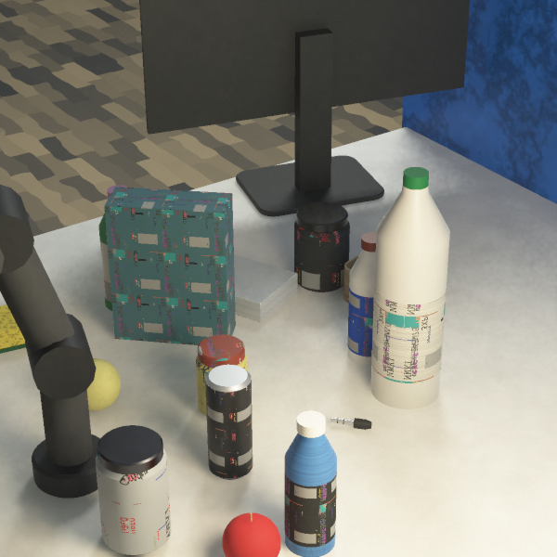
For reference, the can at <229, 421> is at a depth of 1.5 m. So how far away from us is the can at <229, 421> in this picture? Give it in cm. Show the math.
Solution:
Depth = 150.0 cm (given)
There's nothing to calculate: the depth is 150.0 cm.
